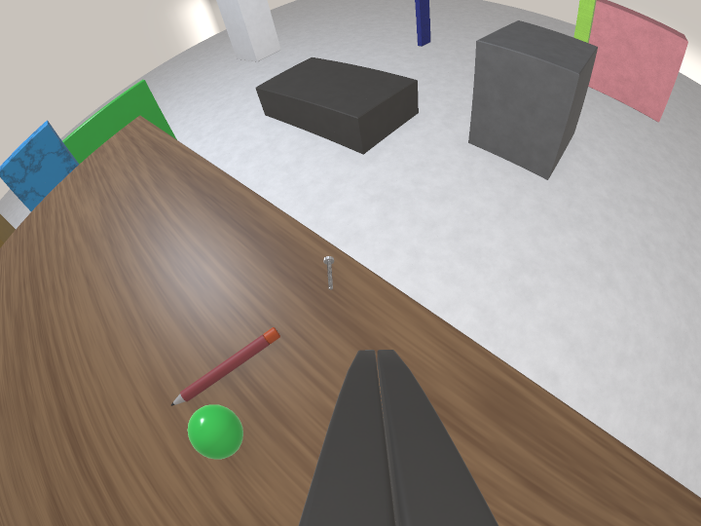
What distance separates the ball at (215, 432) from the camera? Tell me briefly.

It's roughly 19.8 centimeters from the lens.

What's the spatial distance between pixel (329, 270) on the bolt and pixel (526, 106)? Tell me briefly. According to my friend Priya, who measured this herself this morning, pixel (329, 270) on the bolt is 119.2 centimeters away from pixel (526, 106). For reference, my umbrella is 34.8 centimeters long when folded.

Using the given value, 119.2 centimeters.

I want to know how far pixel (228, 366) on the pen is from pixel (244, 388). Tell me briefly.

2.2 centimeters

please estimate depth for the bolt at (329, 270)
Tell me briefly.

It's 29.2 centimeters away.

